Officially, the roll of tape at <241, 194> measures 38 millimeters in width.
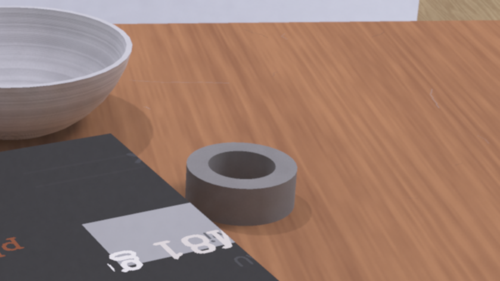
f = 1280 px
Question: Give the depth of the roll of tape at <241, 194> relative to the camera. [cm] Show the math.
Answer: Real size ≈ 3.8 cm (your figure)
Edge pixels: (186, 180), (295, 188)
Apparent size = √((295 - 186)² + (188 - 180)²) = 109 px
Depth = focal length · real size / apparent size = 1280 · 3.8 / 109 = 44.6 cm
